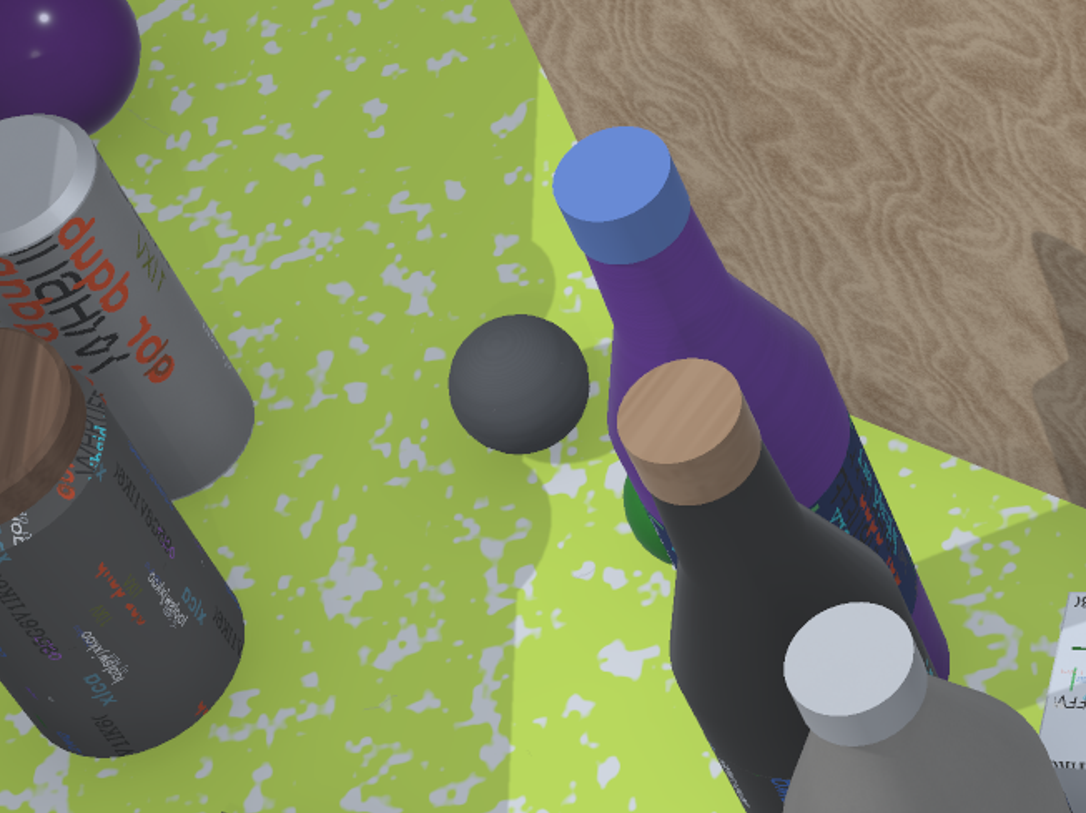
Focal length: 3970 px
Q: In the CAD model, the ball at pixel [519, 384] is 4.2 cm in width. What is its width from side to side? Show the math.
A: Physical span ≈ 4.2 cm, as given
Answer: 4.2 cm
